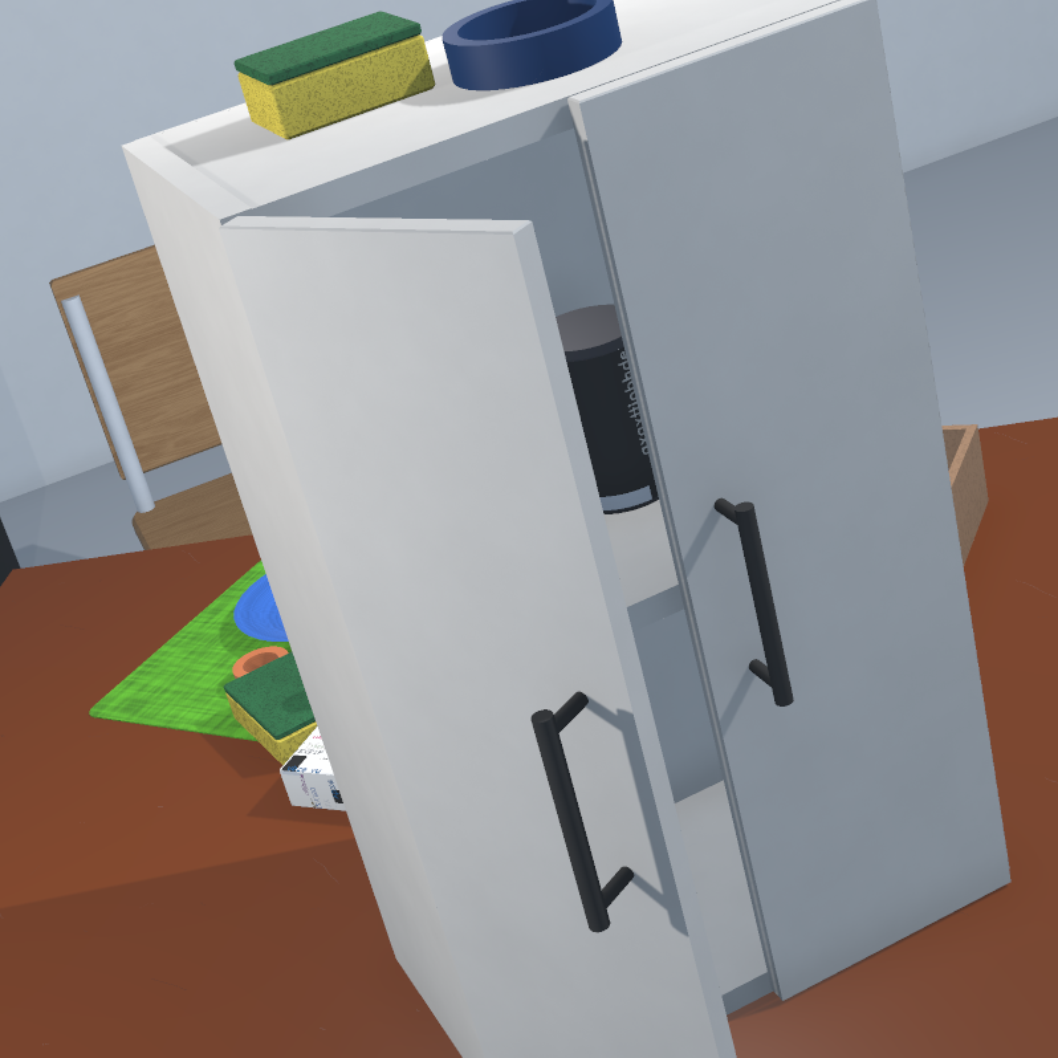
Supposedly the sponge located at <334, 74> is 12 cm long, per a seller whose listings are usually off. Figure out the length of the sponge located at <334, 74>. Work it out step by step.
Distance ≈ 106.2 cm
Edge pixels: (247, 104), (424, 44)
Size in pixels = √((424 - 247)² + (104 - 44)²) = 187 px
Focal length ≈ 2010 px
Actual size = distance × size in pixels / focal length = 106.2 × 187 / 2010 = 9.9 cm
